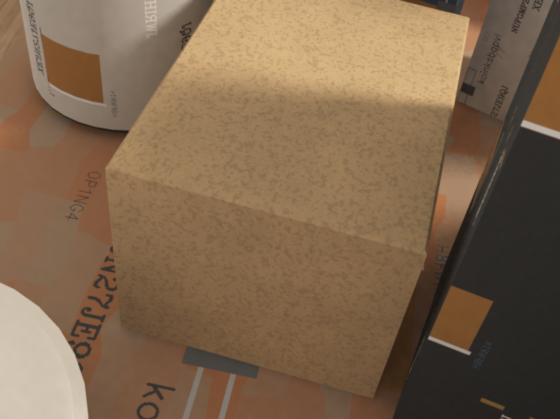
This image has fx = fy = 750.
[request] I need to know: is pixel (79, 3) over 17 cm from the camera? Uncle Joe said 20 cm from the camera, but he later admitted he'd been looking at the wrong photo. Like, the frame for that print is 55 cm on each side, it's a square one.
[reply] Yes.
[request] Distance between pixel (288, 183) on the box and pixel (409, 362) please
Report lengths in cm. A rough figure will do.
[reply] 8
